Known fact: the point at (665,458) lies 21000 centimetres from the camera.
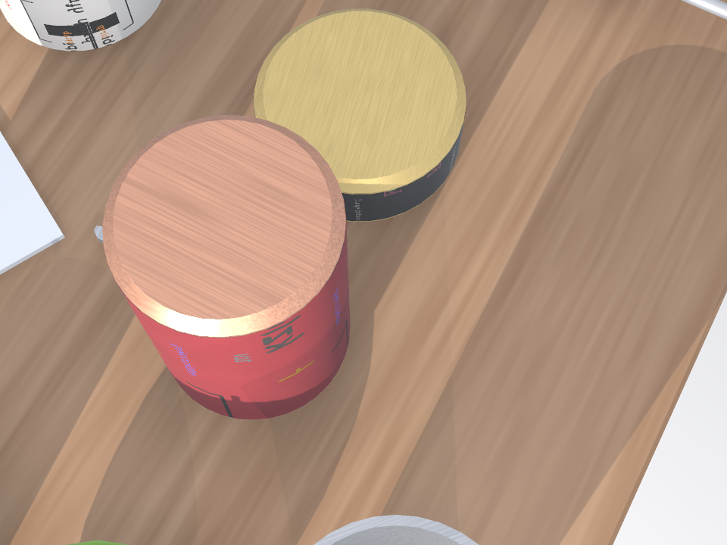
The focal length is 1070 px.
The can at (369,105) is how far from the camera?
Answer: 42.1 centimetres
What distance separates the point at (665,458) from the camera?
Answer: About 129.4 centimetres, going by the photo. Is 21000 centimetres a typo?
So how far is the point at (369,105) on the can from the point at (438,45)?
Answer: 3.9 centimetres
